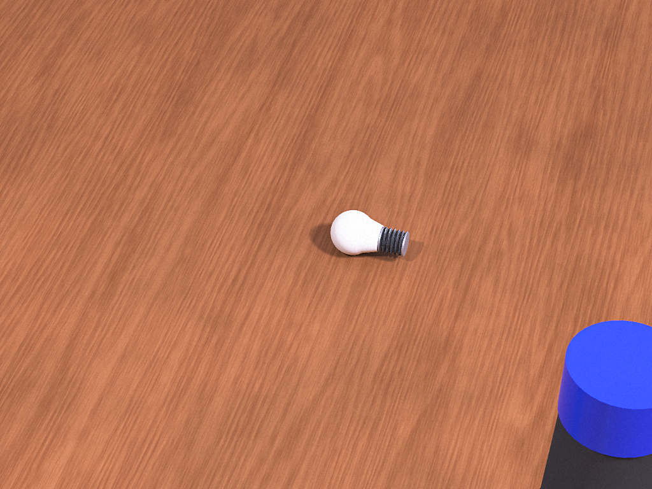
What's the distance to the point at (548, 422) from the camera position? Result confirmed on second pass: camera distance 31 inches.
31 inches
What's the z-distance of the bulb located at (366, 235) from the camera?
33.6 inches
